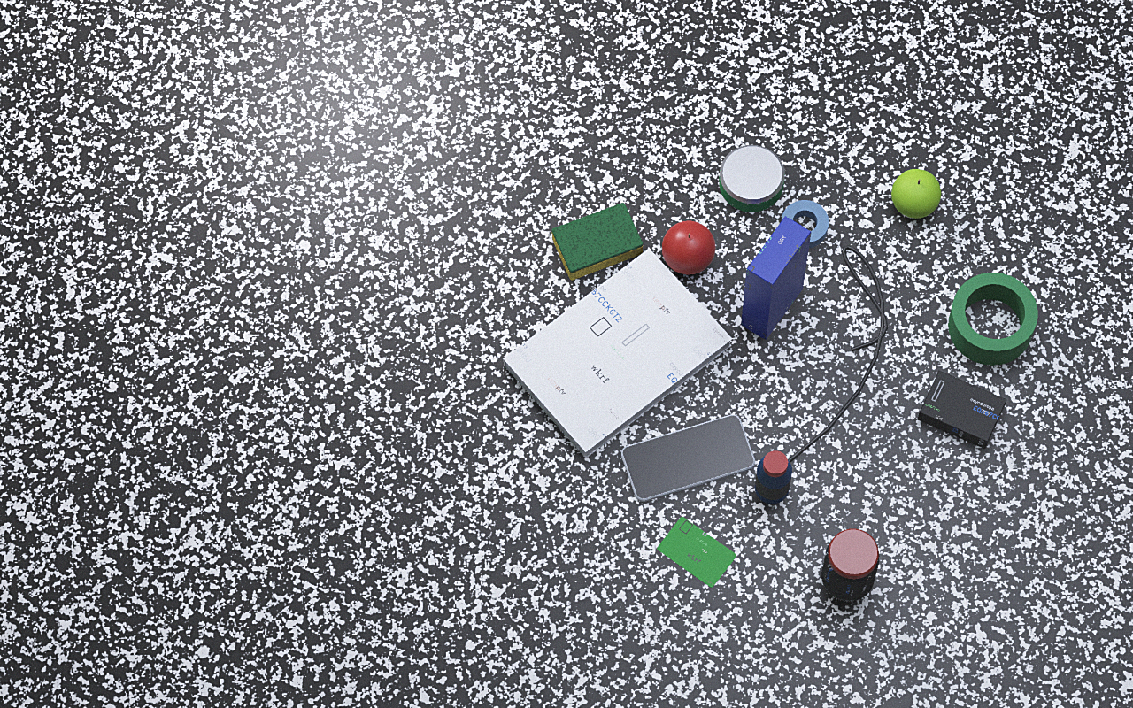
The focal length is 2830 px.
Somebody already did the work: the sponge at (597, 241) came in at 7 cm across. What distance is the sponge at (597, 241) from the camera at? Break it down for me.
Physical size ≈ 7.0 cm (as stated)
Endpoints: (587, 215), (607, 266)
Size in the image = √((607 - 587)² + (266 - 215)²) = 55 px
Depth = focal length · physical size / size in the image = 2830 · 7.0 / 55 = 360.2 cm
